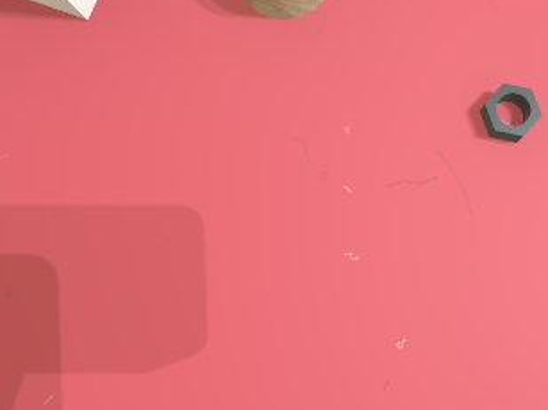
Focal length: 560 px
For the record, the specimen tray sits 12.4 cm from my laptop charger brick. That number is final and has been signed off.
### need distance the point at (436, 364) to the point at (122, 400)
roughly 7.6 cm

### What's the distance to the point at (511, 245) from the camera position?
roughly 13.6 cm

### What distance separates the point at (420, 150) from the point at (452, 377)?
roughly 5.7 cm

